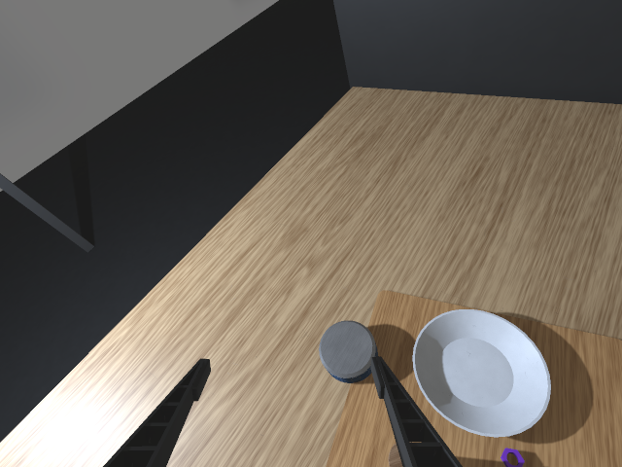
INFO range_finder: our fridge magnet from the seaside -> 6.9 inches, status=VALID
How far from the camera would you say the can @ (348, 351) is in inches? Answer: around 18.1 inches
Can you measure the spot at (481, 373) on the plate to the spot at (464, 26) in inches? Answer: around 29.2 inches
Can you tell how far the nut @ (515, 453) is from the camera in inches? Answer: around 14.2 inches
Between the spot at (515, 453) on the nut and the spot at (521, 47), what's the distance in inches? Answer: around 30.5 inches
